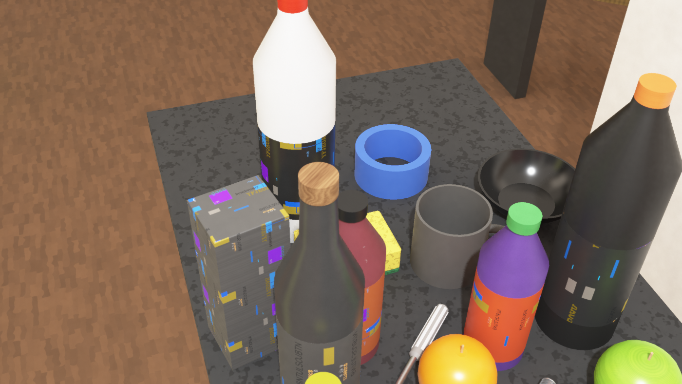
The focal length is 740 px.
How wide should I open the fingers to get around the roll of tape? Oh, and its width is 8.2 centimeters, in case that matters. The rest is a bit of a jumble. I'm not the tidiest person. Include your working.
Actual size ≈ 8.2 cm (given)
There's nothing to calculate: the width is 8.2 cm.
